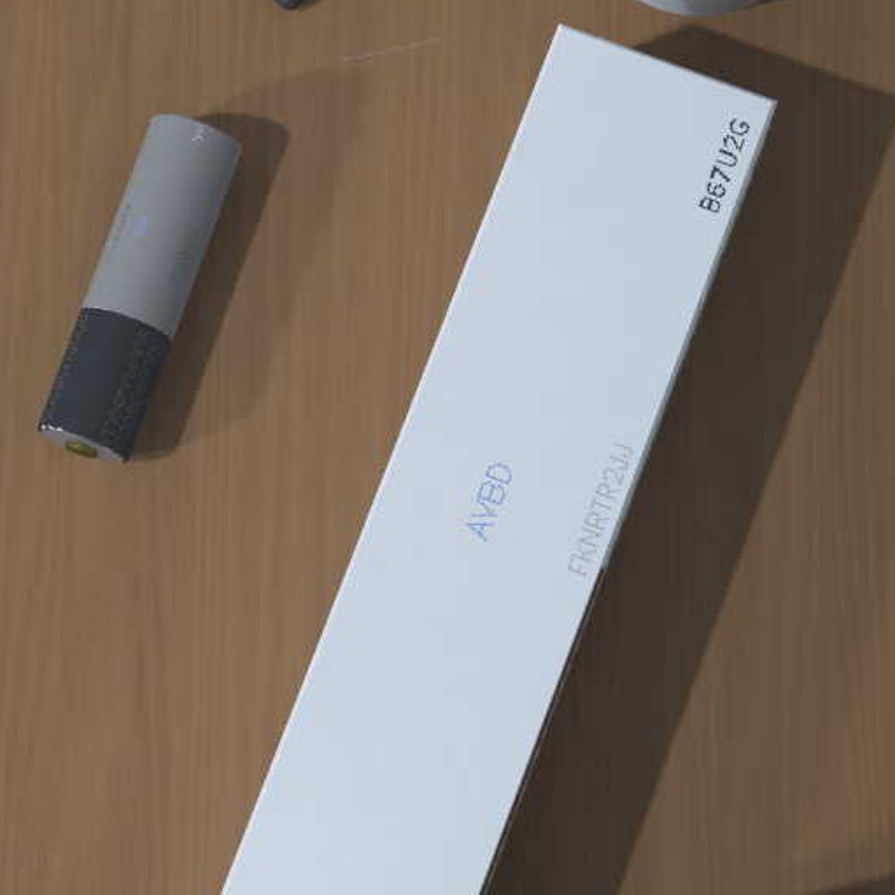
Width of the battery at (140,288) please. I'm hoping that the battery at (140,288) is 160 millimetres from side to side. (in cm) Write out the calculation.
Depth ≈ 70.0 cm
Endpoints: (95, 271), (185, 305)
Span in pixels = √((185 - 95)² + (305 - 271)²) = 96 px
Focal length ≈ 3720 px
Physical span = depth · span in pixels / focal length = 70.0 · 96 / 3720 = 1.8 cm
